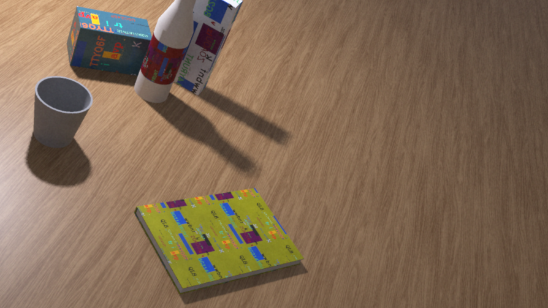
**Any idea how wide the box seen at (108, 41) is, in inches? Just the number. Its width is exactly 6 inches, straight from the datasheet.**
6

